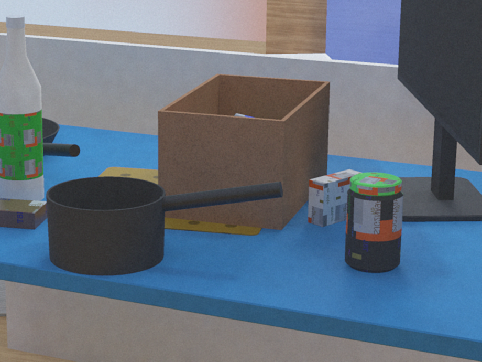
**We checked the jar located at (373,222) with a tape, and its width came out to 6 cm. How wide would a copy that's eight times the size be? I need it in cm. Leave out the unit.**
48

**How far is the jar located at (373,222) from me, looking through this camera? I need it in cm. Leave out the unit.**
144

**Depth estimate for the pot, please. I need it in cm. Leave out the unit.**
145

